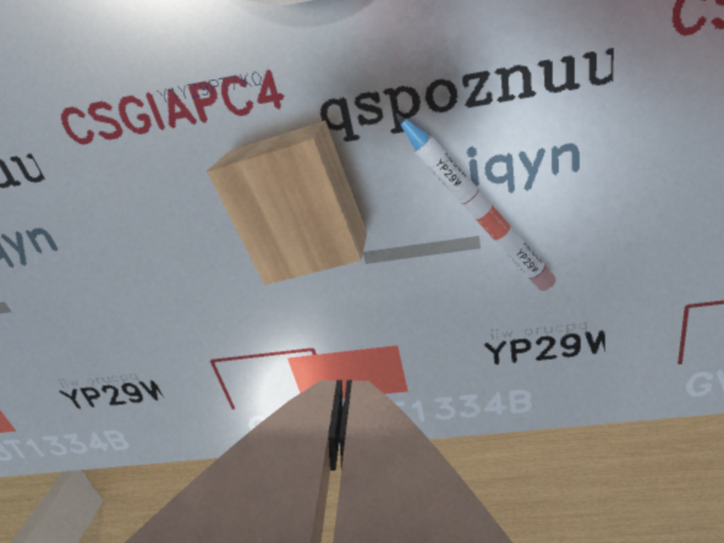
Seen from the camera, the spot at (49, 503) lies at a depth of 51.8 inches.
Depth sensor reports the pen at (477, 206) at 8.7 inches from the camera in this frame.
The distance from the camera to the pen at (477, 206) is 8.7 inches.
